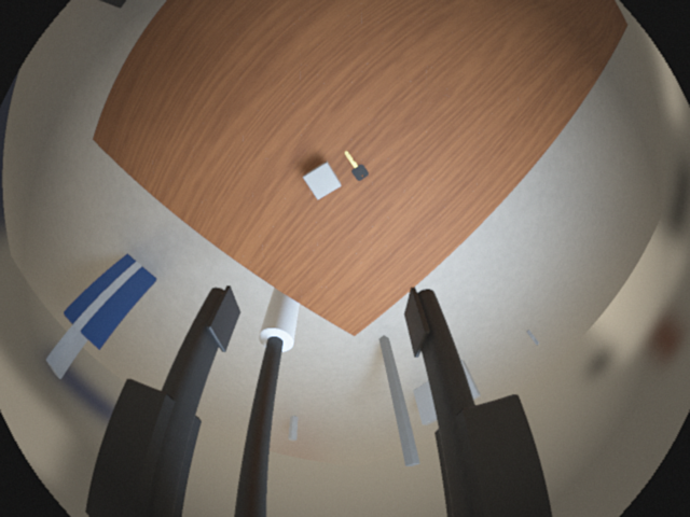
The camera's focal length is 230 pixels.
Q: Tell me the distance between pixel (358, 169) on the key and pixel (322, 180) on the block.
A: 7.3 cm
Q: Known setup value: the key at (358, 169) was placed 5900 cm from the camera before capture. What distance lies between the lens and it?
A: About 38.3 cm, going by the photo. Is 5900 cm a typo?
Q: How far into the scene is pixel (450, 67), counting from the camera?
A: 29.3 cm
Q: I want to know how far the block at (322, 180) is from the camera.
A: 35 cm
